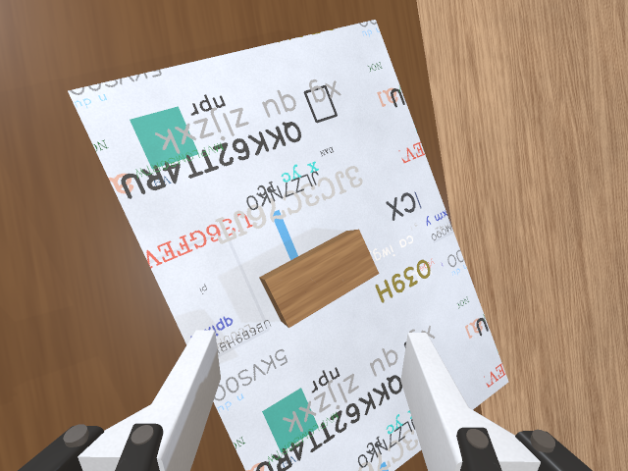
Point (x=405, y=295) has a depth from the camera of 7 in.
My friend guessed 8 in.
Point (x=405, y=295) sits 7 in from the camera.
